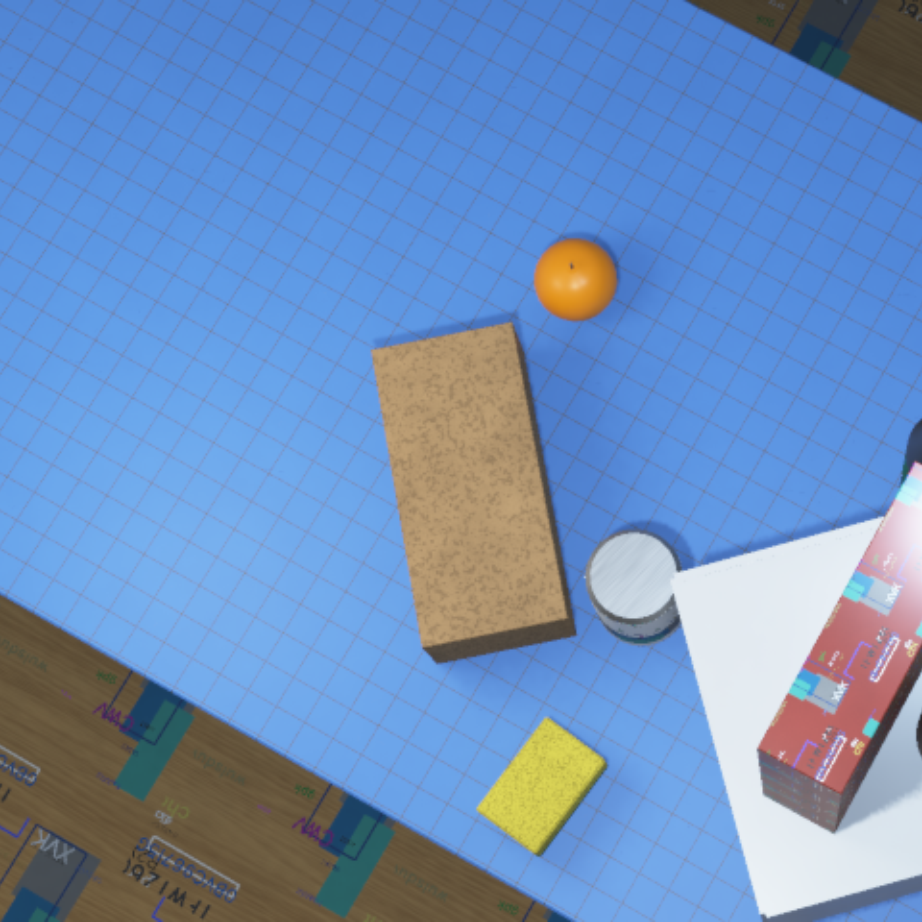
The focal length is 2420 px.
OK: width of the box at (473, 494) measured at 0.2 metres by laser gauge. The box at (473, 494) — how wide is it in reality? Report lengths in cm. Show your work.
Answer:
Real size ≈ 20.0 cm, as given
There's nothing to calculate: the width is 20.0 cm.
